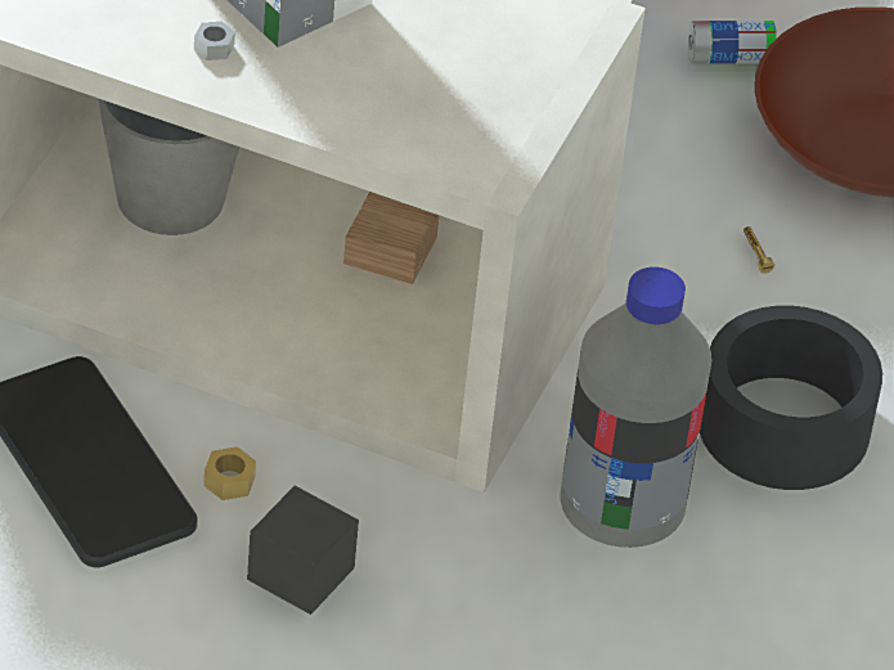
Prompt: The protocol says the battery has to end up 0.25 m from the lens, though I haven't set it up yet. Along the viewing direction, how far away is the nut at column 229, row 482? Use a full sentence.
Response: The distance from the camera to the nut at column 229, row 482 is 2.42 m.

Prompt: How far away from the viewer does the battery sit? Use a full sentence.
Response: Relative to the camera, the battery sits at a depth of 2.65 m.

